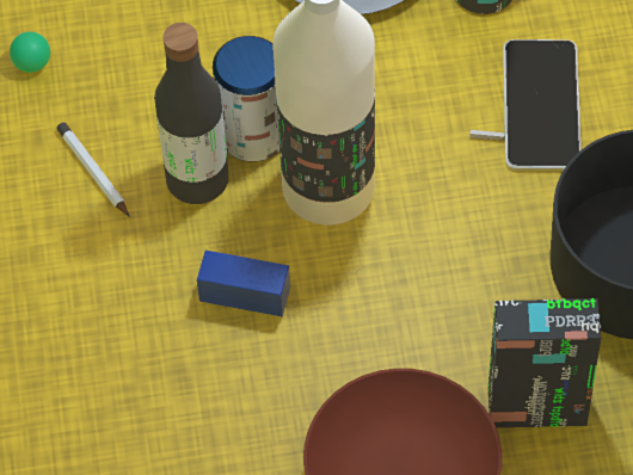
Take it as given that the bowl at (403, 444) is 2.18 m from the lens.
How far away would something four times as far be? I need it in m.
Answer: 8.72
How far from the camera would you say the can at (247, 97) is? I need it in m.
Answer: 2.24
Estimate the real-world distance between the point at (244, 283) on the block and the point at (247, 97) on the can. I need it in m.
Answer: 0.17
